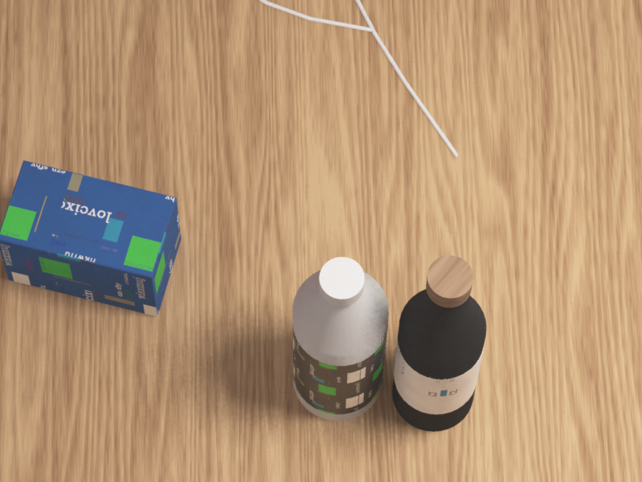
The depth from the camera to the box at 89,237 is 1.79 metres.
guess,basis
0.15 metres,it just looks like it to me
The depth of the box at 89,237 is 1.79 metres.
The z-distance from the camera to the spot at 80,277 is 1.82 metres.
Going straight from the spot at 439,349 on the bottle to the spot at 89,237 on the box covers 0.28 metres.
